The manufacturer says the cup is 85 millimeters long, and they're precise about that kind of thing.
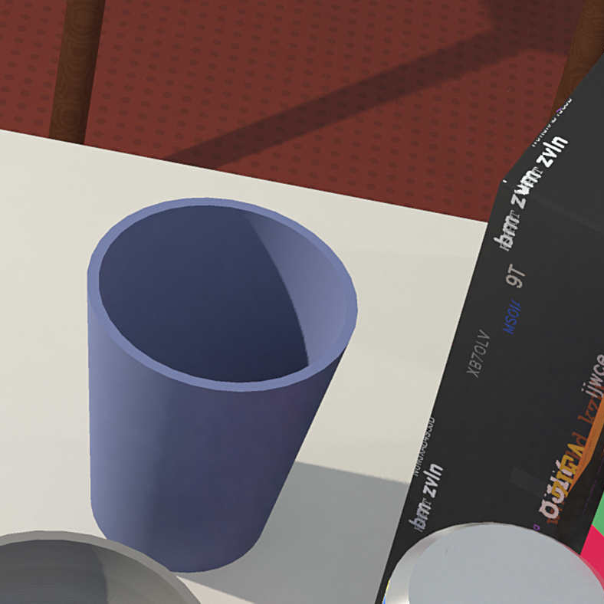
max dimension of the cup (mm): 85
